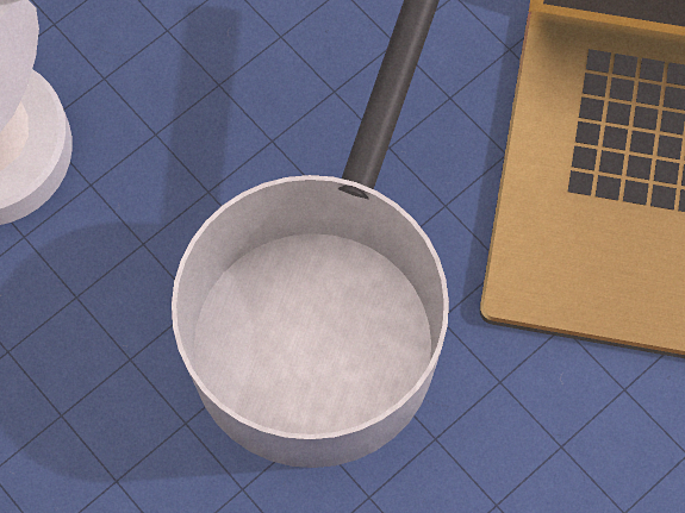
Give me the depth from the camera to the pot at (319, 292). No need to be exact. 104 cm
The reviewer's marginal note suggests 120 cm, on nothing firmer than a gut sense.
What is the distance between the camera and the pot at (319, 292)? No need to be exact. 104 cm
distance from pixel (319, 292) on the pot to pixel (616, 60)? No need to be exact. 27 cm
